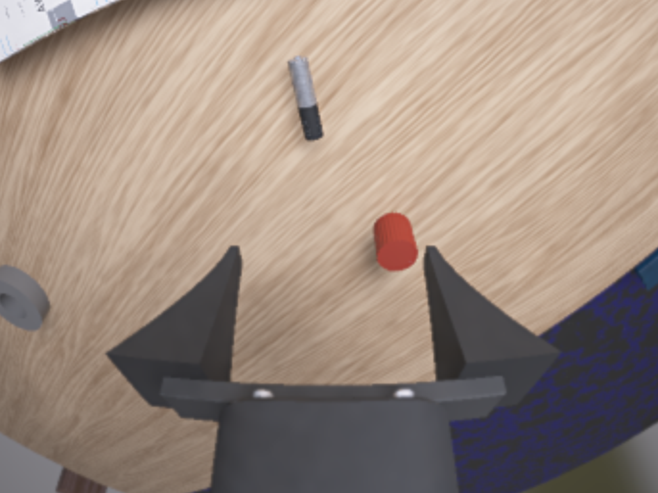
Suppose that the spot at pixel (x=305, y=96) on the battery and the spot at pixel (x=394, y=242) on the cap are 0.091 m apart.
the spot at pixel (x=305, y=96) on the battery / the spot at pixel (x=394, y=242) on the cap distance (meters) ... 0.091
